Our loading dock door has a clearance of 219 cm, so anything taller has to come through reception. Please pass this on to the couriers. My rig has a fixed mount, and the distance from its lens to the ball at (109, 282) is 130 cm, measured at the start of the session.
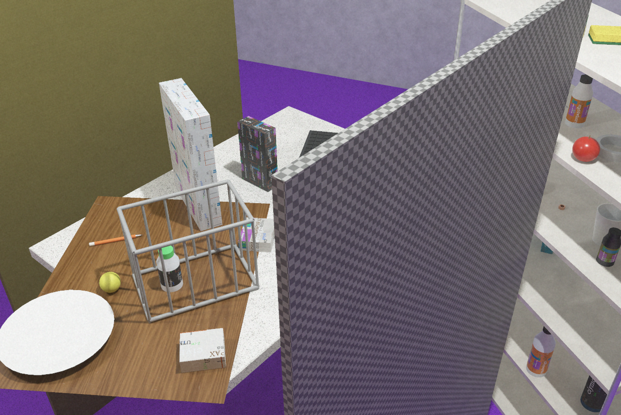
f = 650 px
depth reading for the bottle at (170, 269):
129 cm
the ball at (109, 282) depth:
130 cm
